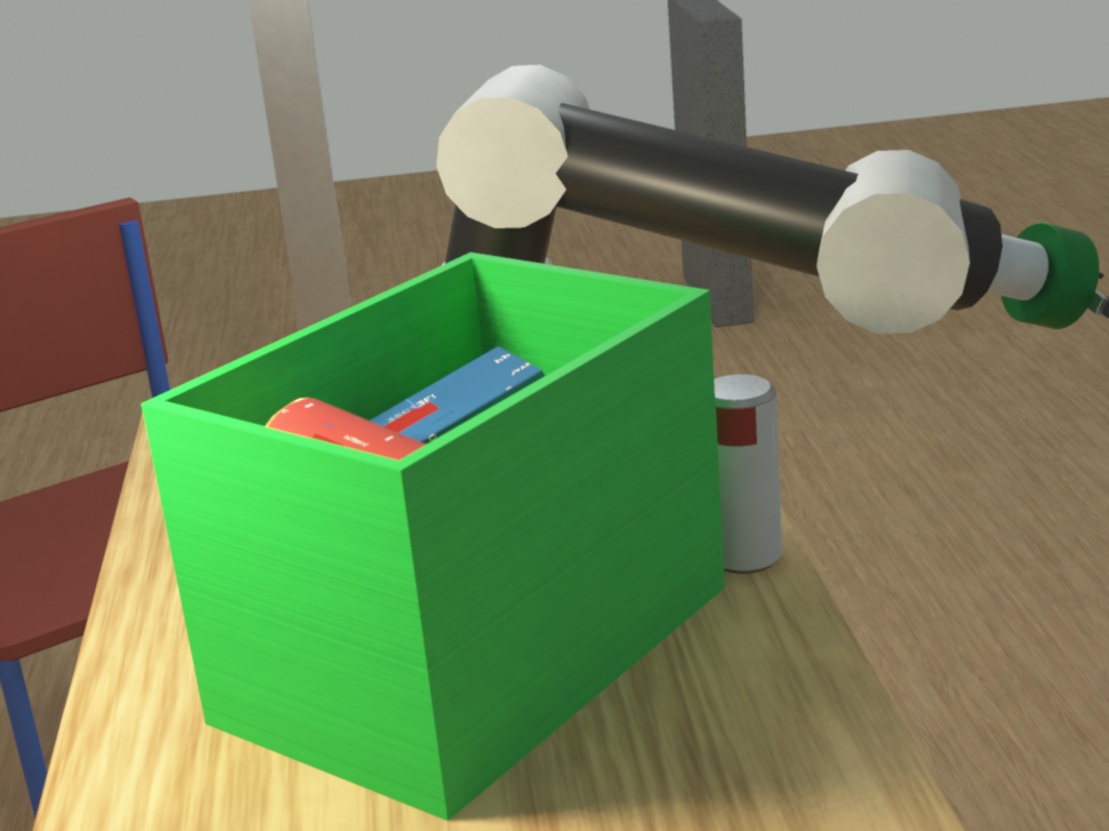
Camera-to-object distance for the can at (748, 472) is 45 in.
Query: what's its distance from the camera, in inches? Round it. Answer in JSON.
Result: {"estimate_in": 45}
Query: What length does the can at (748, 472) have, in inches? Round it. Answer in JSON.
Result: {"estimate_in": 5}
